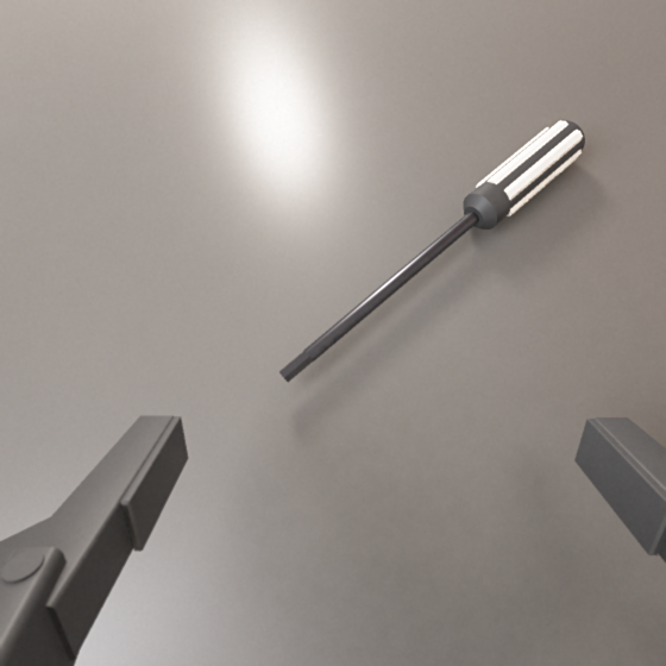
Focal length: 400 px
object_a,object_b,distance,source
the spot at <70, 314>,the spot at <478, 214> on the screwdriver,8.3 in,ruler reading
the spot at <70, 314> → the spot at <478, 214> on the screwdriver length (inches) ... 8.3
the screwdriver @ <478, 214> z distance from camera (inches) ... 7.5
